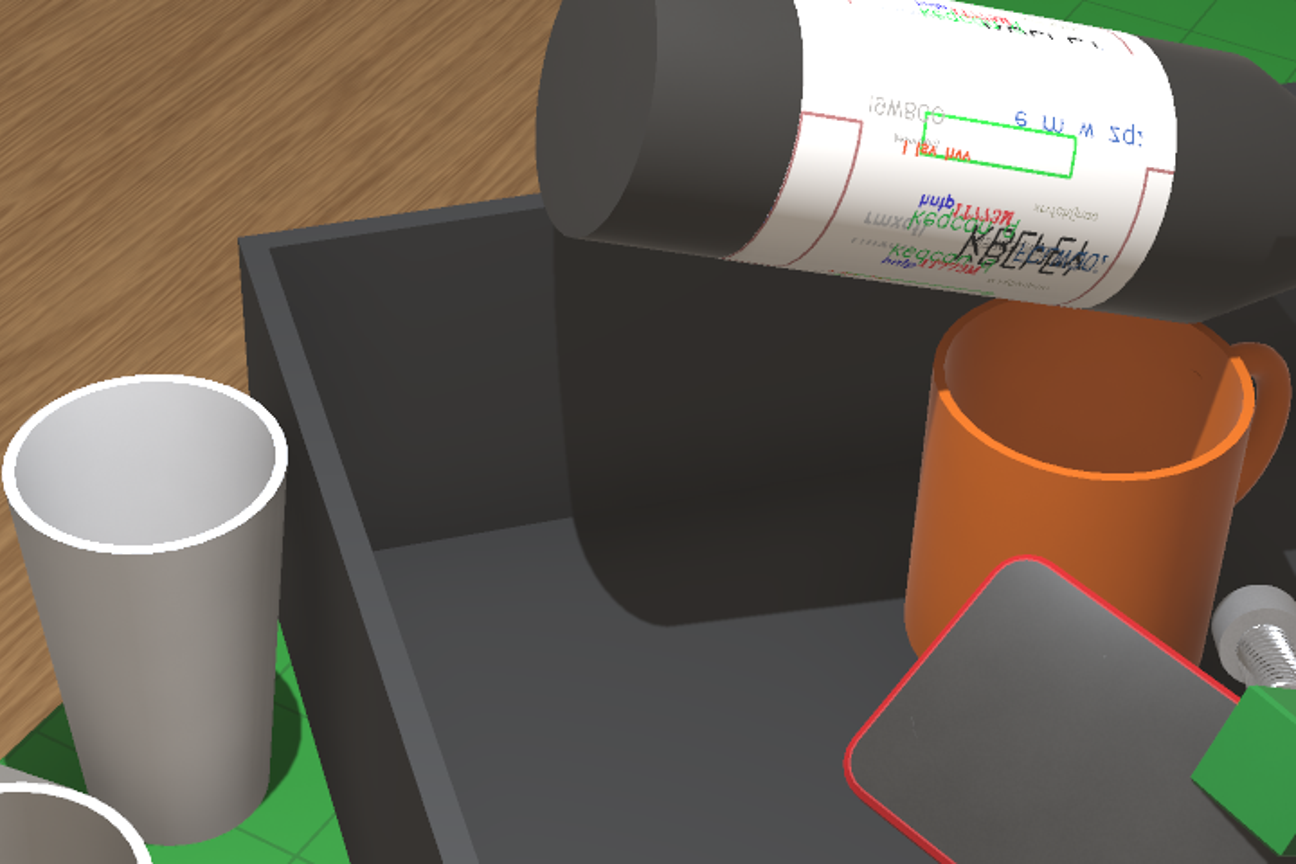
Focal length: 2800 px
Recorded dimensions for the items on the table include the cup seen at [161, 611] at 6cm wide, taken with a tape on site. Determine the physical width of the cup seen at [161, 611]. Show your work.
True span = 6.0 cm (from the question)
So the width is 6.0 cm.
